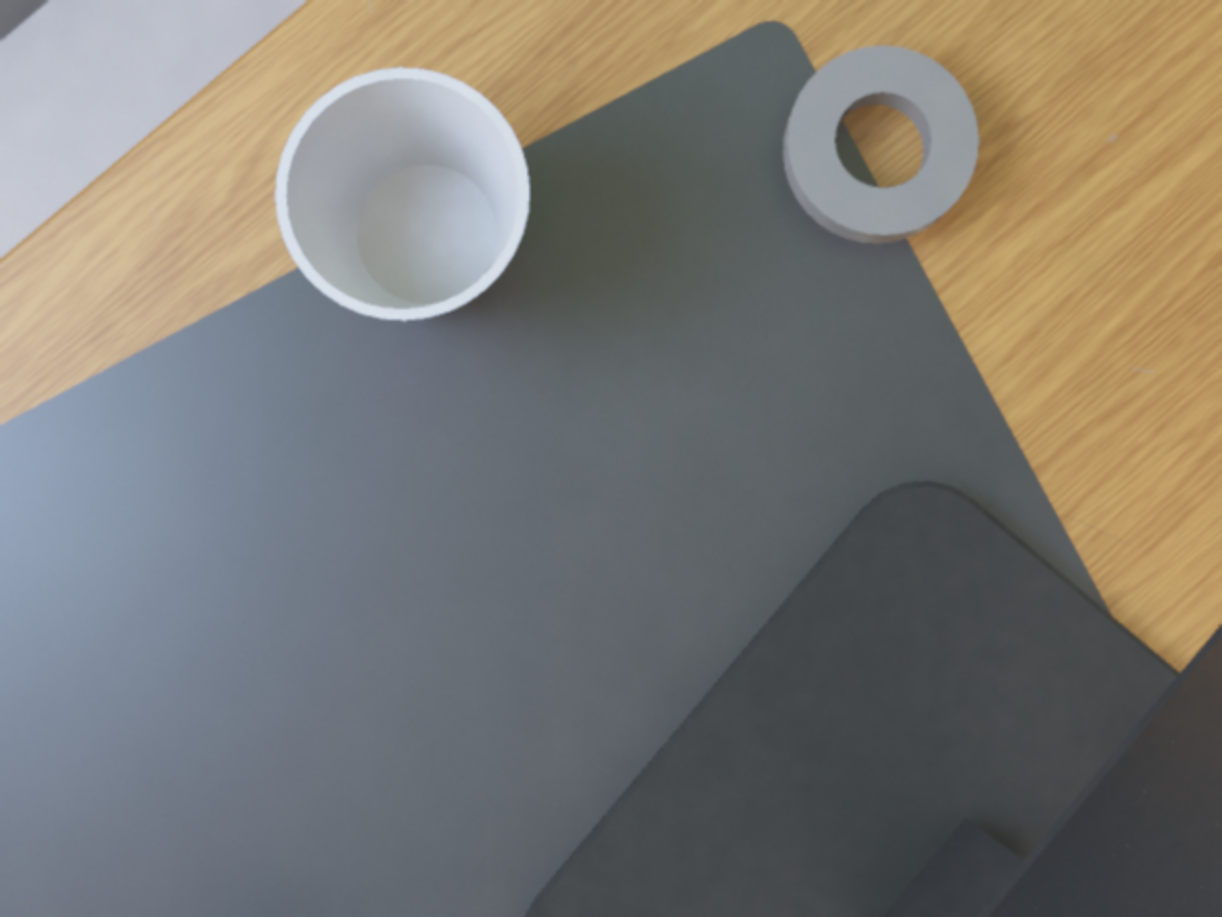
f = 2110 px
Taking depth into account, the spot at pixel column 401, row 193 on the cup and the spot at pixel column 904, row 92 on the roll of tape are 17.1 cm apart.
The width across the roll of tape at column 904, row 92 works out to 6.5 cm.
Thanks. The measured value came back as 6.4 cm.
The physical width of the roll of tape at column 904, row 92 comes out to 6.4 cm.
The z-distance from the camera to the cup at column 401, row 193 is 69.7 cm.
